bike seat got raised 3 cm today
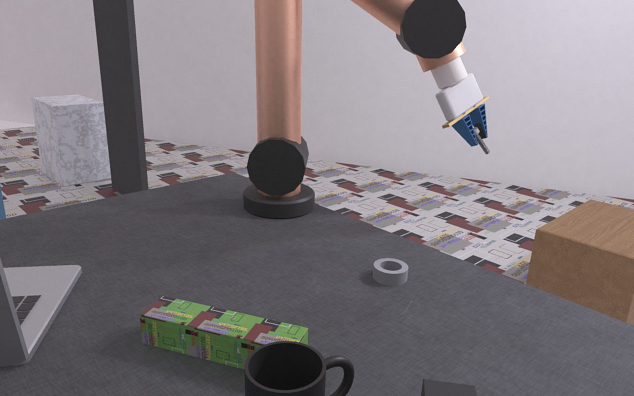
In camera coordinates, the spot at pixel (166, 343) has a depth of 56 cm.
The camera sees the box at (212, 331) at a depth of 53 cm.
